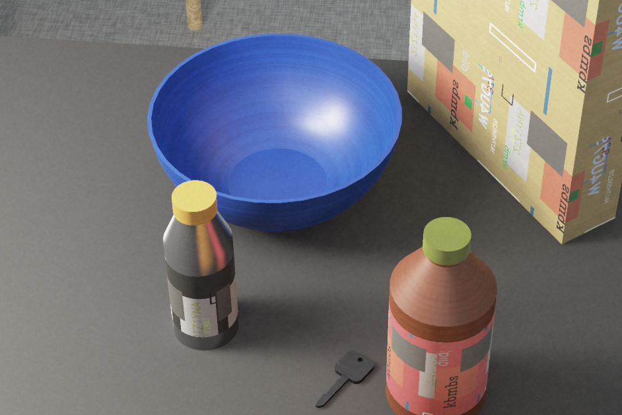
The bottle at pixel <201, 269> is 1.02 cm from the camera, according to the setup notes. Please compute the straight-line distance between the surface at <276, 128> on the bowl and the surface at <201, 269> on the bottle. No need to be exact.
0.24 m.
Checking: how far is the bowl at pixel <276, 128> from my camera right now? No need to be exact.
1.24 m.
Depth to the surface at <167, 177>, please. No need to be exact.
1.21 m.
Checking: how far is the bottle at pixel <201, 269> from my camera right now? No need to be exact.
I think there's been a mix-up: it looks like 1.02 m, not 1.02 cm.
